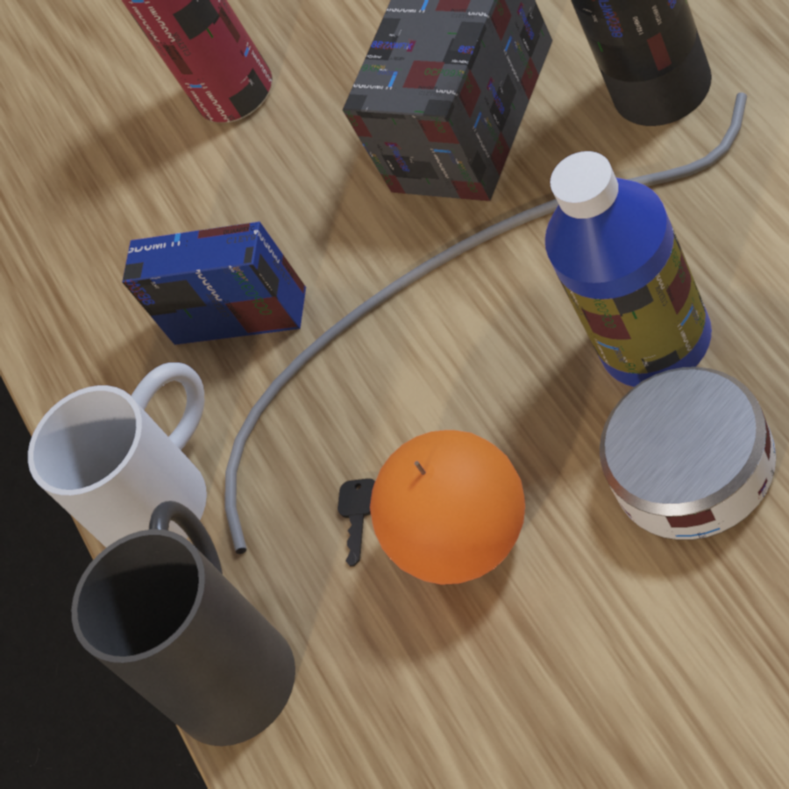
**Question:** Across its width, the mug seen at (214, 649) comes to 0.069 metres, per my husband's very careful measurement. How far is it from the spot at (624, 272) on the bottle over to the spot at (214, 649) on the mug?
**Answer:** 0.269 metres

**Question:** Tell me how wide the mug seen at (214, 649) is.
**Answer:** I'll go with the given 0.069 metres.

